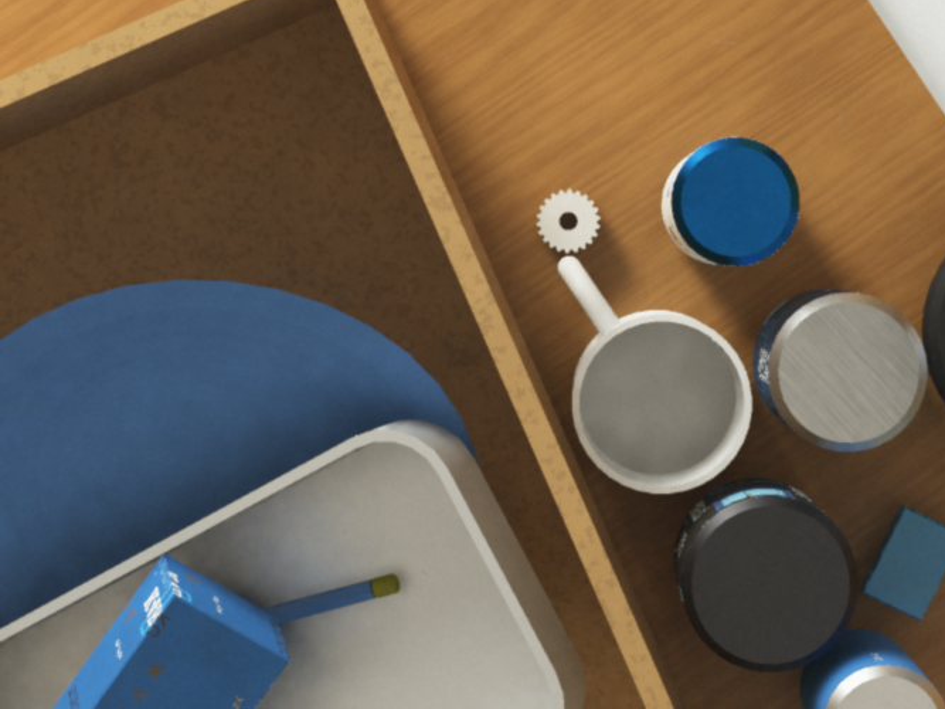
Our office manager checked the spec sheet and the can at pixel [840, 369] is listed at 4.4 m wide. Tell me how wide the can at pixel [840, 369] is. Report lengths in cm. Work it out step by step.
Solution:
4.4 m can't be right, so I'll go by the picture.
Distance from the camera: about 134.6 cm
Edges: (820, 445), (858, 294)
Size in the image = sqrt((858 - 820)^2 + (445 - 294)^2) = 156 px
Focal length: about 3260 px
Actual size = distance from the camera * size in the image / focal length = 134.6 * 156 / 3260 = 6.4 cm
